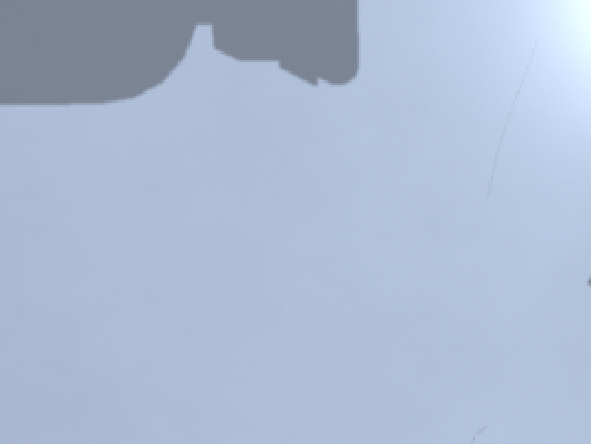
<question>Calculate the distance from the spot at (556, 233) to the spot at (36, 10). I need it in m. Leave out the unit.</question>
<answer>0.144</answer>
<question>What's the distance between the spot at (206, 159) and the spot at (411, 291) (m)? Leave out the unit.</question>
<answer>0.068</answer>
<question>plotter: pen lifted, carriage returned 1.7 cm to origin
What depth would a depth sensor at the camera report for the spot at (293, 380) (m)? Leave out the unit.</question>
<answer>0.28</answer>
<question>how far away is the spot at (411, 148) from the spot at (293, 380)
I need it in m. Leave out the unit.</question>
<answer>0.081</answer>
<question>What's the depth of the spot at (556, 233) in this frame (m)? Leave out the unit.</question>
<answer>0.254</answer>
